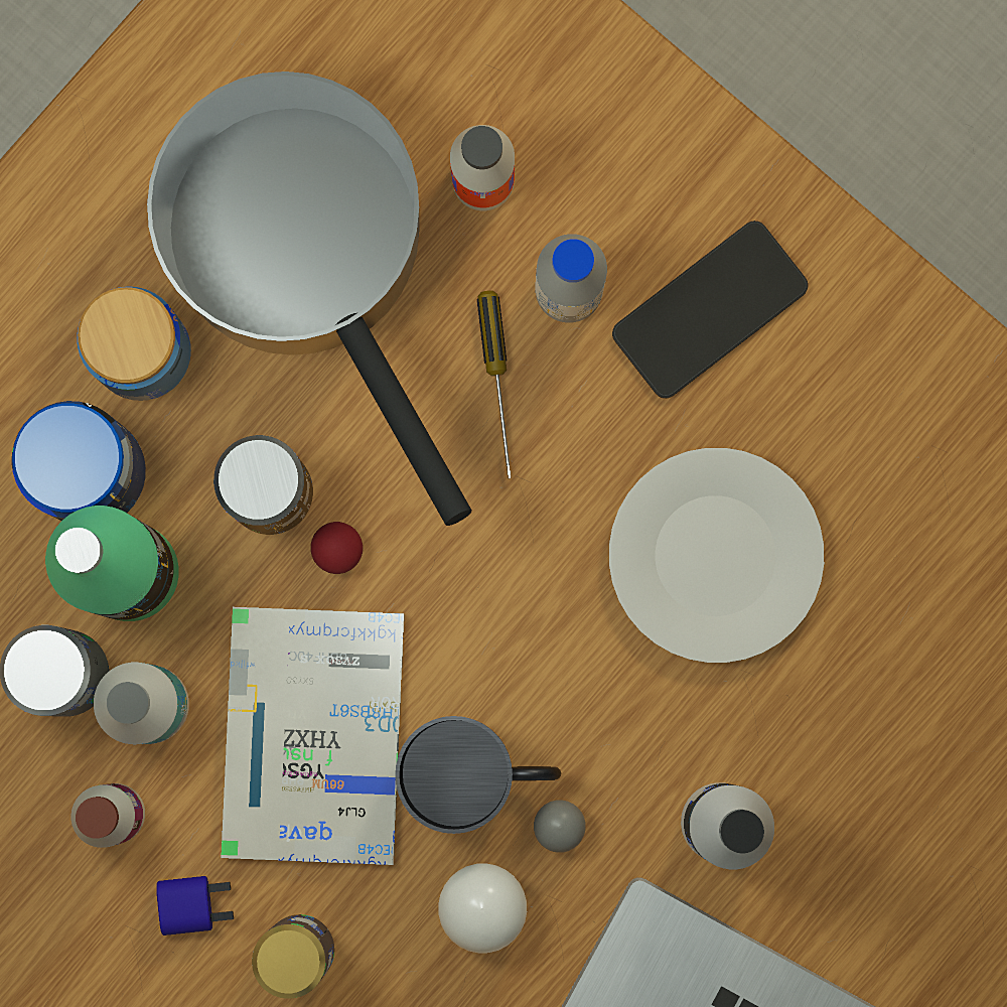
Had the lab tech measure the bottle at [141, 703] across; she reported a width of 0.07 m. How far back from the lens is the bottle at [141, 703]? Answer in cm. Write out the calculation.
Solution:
Real size = 7.0 cm (given)
Endpoints: (141, 663), (141, 743)
Apparent size = 743 - 663 = 80 px
Focal length: about 3250 px
Distance from the camera = focal length * real size / apparent size = 3250 * 7.0 / 80 = 284.4 cm
